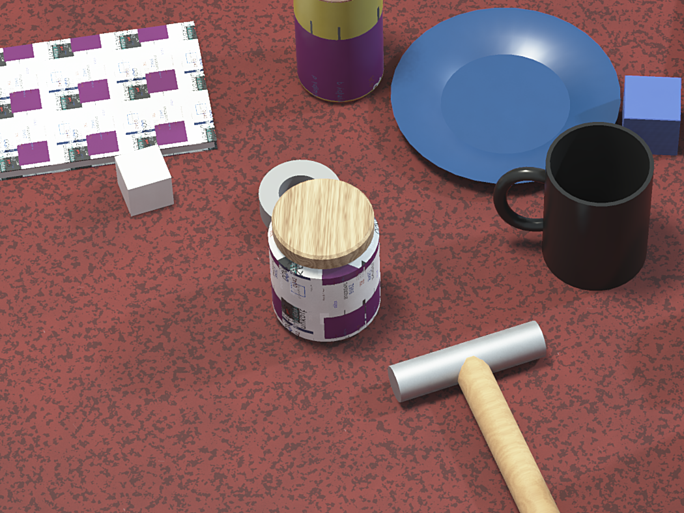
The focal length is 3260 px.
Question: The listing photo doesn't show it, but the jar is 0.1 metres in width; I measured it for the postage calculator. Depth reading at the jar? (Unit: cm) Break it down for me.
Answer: Physical span = 10.0 cm (from the question)
Edge pixels: (269, 261), (379, 258)
Span in the image = √((379 - 269)² + (261 - 258)²) = 110 px
Depth = focal length · physical span / span in the image = 3260 · 10.0 / 110 = 296.4 cm
